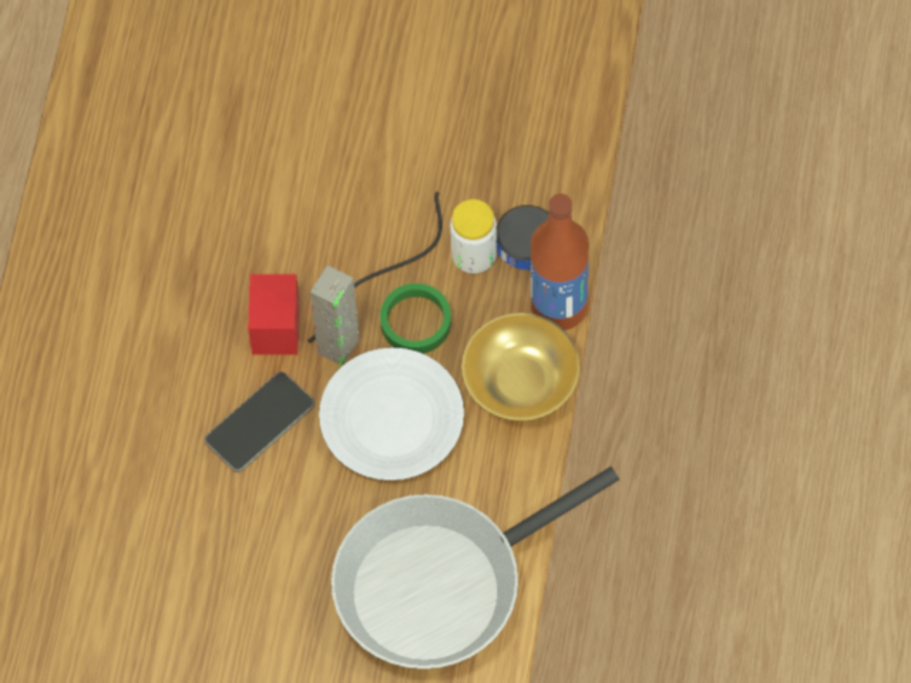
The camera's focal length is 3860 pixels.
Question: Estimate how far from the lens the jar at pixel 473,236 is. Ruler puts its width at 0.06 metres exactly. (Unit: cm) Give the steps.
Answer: Actual size = 6.0 cm (from the question)
Endpoints: (452, 237), (496, 235)
Apparent size = √((496 − 452)² + (237 − 235)²) = 44 px
Distance = focal length × actual size ÷ apparent size = 3860 × 6.0 ÷ 44 = 526.4 cm
